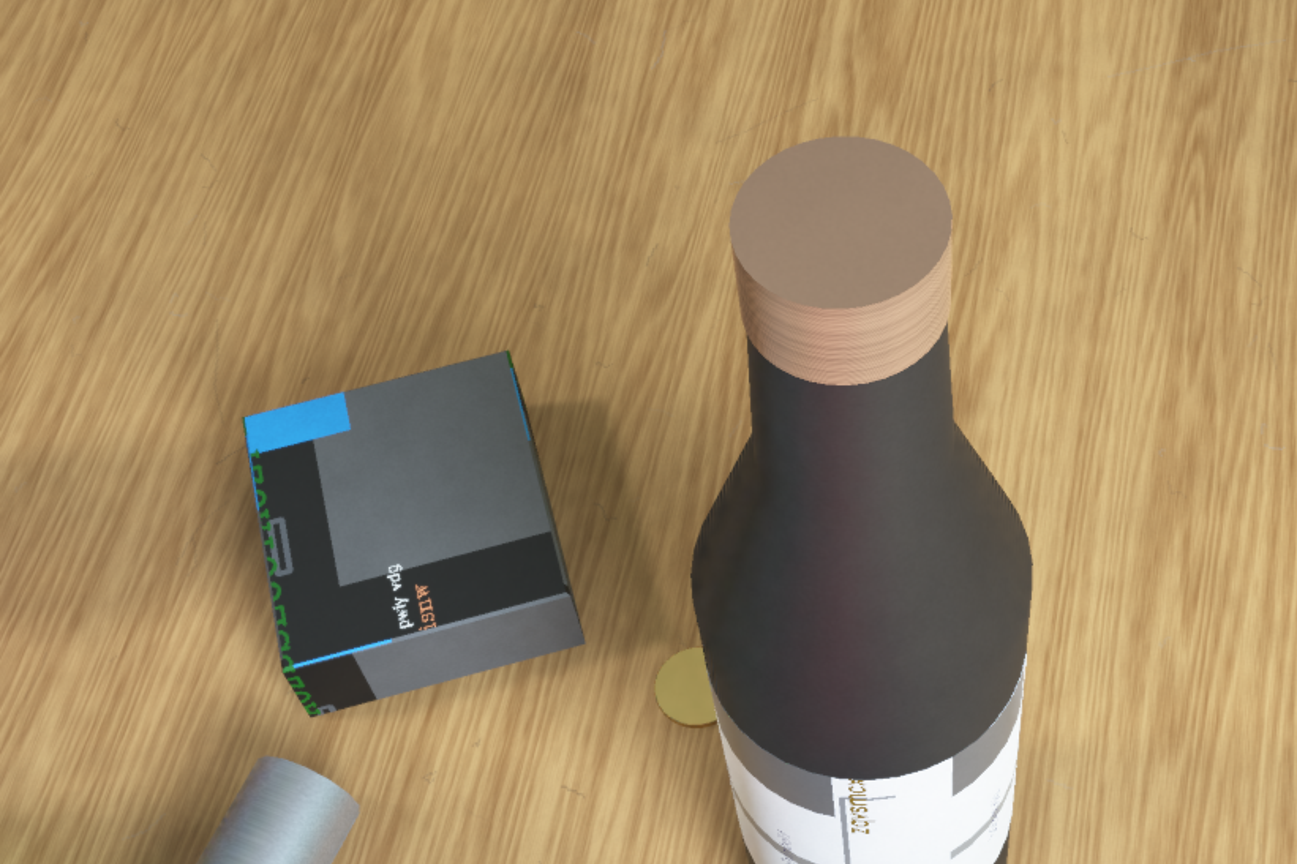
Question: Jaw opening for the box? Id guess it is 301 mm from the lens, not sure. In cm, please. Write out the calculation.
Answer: Distance from the camera ≈ 48.4 cm
Endpoints: (266, 569), (548, 498)
Size in pixels = √((548 - 266)² + (569 - 498)²) = 291 px
Focal length ≈ 1960 px
Physical size = distance from the camera · size in pixels / focal length = 48.4 · 291 / 1960 = 7.2 cm
